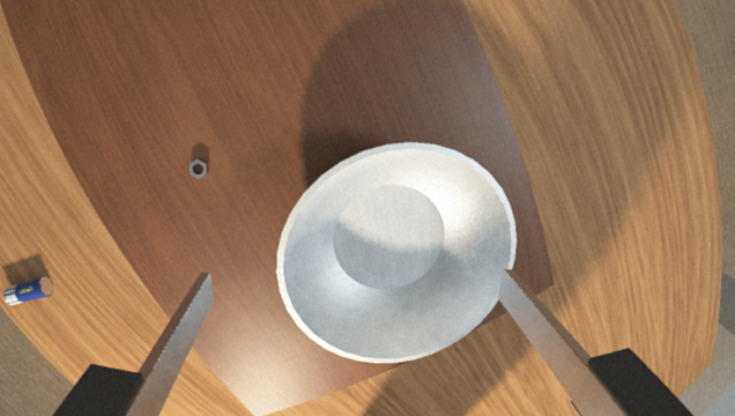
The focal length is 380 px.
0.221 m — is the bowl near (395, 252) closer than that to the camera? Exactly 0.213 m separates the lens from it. yes
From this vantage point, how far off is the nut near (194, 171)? about 0.183 m
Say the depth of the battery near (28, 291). about 0.179 m
